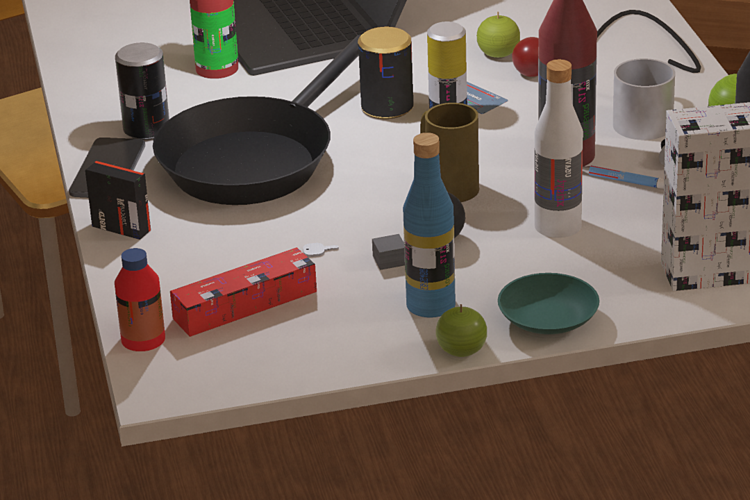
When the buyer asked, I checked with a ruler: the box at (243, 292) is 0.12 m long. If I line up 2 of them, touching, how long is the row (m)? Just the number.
0.24
